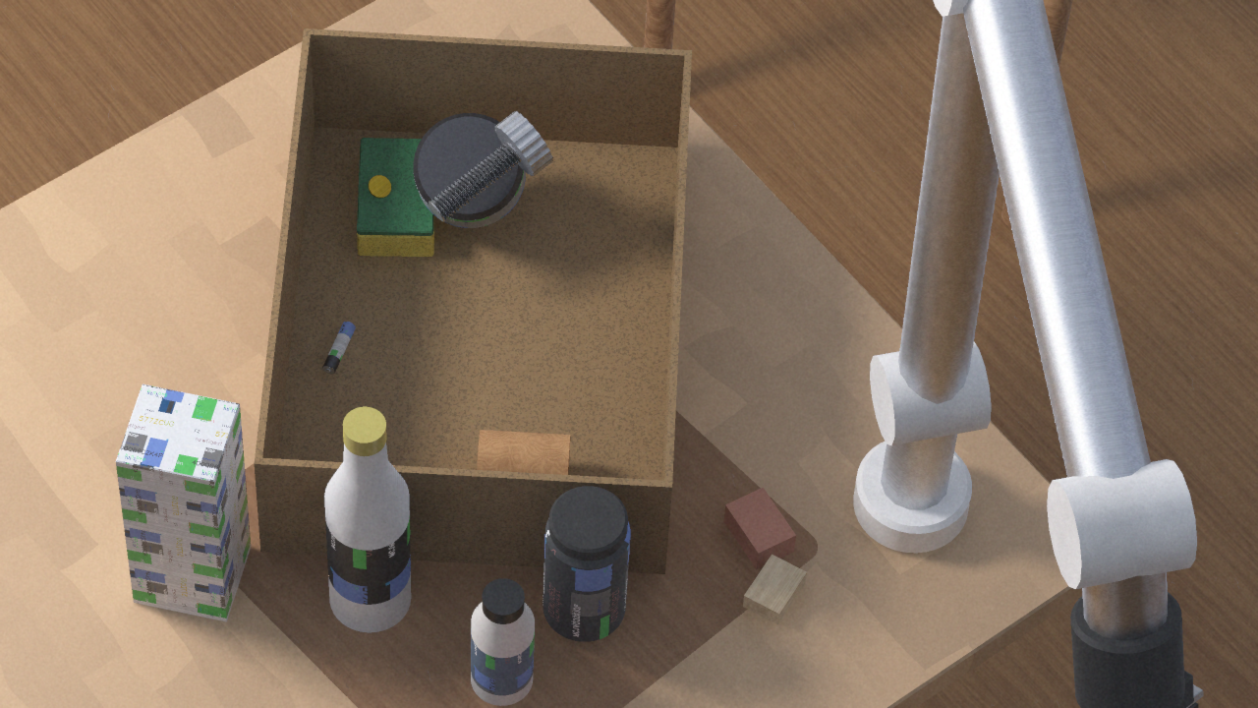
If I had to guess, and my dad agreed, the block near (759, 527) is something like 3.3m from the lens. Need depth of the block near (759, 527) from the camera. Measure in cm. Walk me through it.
True size: about 3.8 cm
Opposite edges: (738, 542), (780, 514)
Apparent size = sqrt((780 - 738)^2 + (542 - 514)^2) = 50 px
Focal length: about 4090 px
Distance from the camera = focal length * true size / apparent size = 4090 * 3.8 / 50 = 310.8 cm
